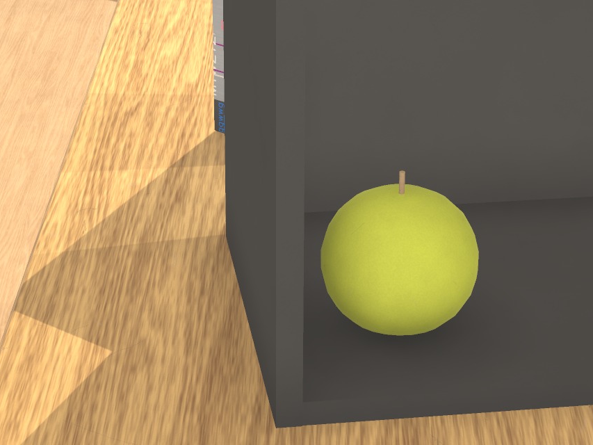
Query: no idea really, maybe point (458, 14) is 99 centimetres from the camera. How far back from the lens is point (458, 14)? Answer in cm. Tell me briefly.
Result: Approximately 90.8 centimetres.
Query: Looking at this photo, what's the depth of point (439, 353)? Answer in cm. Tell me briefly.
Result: Roughly 80.4 centimetres from the viewpoint.
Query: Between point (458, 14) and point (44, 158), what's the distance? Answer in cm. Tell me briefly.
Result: Straight line: 183.8 centimetres.
